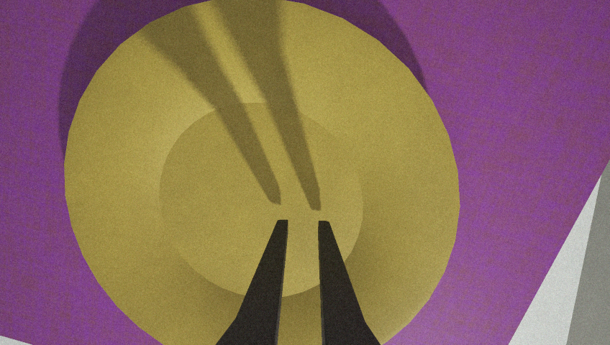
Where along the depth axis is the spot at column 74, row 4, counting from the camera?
About 12.3 centimeters.
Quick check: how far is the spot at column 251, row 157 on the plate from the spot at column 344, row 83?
Close to 5.1 centimeters.
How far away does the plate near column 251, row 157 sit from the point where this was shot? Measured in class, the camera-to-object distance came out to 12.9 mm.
That 12.9 mm doesn't fit this picture. I'd estimate 12.9 centimeters.
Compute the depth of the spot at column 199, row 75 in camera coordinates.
Maybe 11.6 centimeters.
